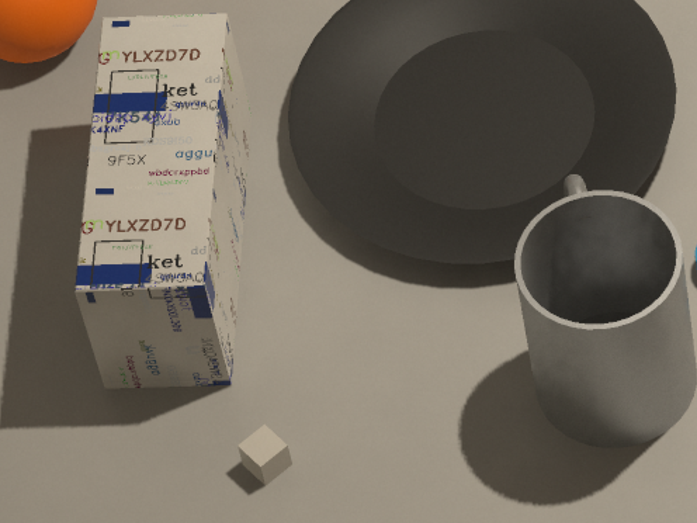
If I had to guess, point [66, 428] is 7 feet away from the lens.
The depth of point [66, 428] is 7.8 feet.
